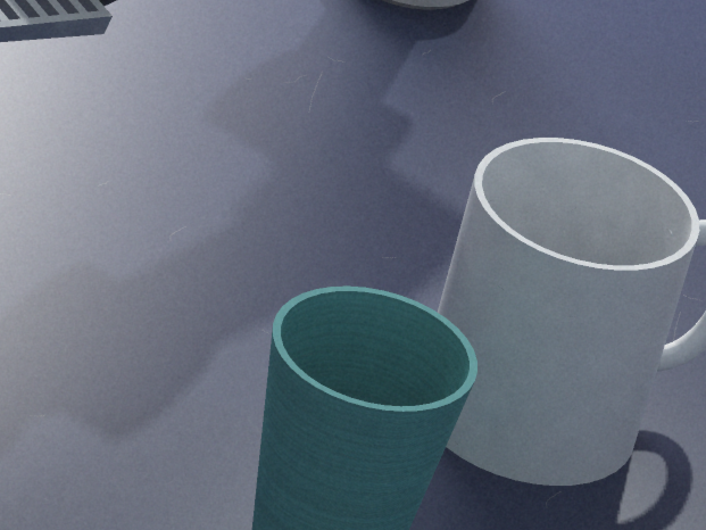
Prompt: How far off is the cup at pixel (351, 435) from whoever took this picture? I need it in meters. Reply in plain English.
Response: Measured from the camera, the cup at pixel (351, 435) is 1.69 metres away.

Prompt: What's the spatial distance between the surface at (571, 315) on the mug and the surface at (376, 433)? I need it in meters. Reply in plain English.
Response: A straight line from the surface at (571, 315) on the mug to the surface at (376, 433) would be 0.13 metres long.

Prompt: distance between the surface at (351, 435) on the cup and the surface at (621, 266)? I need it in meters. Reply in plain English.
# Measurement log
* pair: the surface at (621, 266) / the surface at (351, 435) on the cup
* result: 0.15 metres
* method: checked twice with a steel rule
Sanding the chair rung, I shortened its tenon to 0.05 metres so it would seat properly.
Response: Between the surface at (351, 435) on the cup and the surface at (621, 266), the distance is 0.15 metres.

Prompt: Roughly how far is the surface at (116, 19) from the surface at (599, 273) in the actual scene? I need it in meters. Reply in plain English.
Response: Going straight from the surface at (116, 19) to the surface at (599, 273) covers 0.36 metres.

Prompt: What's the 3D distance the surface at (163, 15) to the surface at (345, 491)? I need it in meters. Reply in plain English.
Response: Going straight from the surface at (163, 15) to the surface at (345, 491) covers 0.42 metres.

